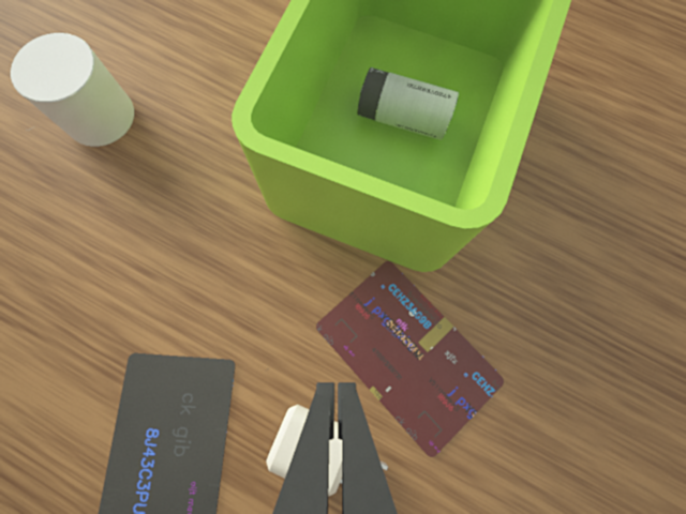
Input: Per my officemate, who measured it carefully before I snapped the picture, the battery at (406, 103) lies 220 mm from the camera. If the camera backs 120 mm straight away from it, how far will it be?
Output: 340 mm
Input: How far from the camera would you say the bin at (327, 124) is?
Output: 243 mm
